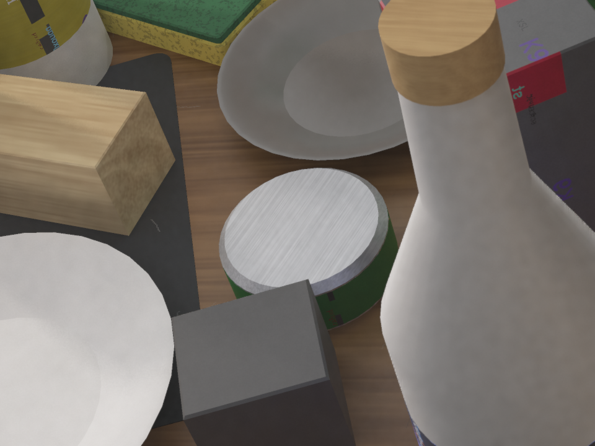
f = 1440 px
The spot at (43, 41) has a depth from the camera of 82.6 cm.
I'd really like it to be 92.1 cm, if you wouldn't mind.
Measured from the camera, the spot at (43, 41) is 82.6 cm away.
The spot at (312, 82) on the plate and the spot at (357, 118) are 4.5 cm apart.
